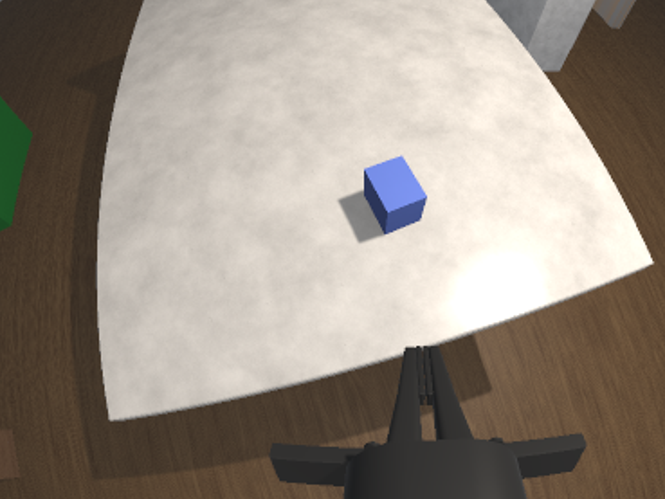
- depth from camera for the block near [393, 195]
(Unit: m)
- 0.401 metres
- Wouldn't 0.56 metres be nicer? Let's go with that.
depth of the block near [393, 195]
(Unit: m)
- 0.401 metres
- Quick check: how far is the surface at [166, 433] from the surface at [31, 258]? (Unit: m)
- 0.931 metres
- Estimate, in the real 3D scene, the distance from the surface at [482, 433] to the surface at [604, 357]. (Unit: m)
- 0.472 metres
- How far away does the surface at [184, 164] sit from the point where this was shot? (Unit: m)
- 0.51 metres
